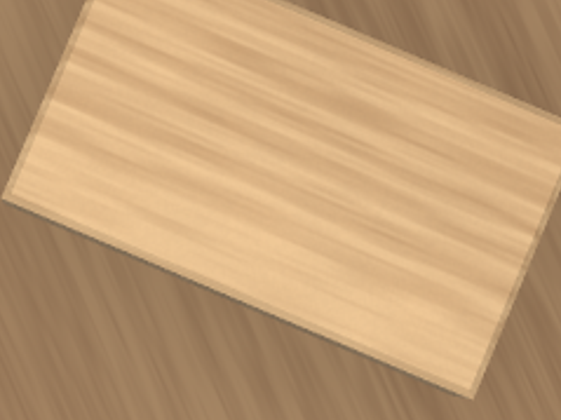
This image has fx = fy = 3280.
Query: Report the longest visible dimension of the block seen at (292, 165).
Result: approx. 0.09 metres
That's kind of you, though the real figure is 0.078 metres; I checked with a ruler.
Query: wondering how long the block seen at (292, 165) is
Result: 0.078 metres
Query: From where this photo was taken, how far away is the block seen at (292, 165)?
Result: approx. 0.505 metres
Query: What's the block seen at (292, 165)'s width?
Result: approx. 0.045 metres
